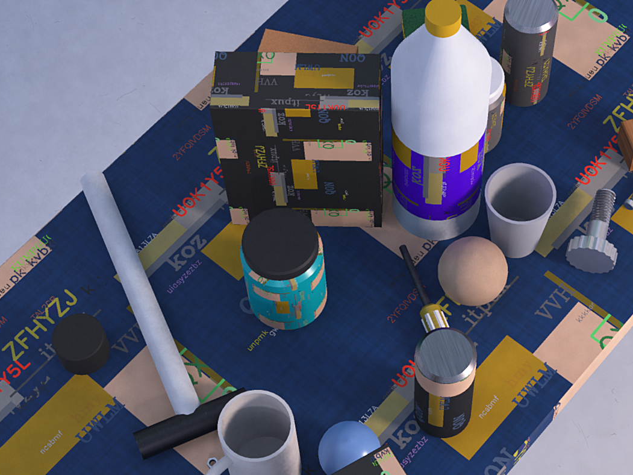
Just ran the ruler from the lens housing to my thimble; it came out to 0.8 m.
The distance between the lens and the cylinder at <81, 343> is 1.41 m.
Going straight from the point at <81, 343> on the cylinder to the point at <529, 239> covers 0.44 m.
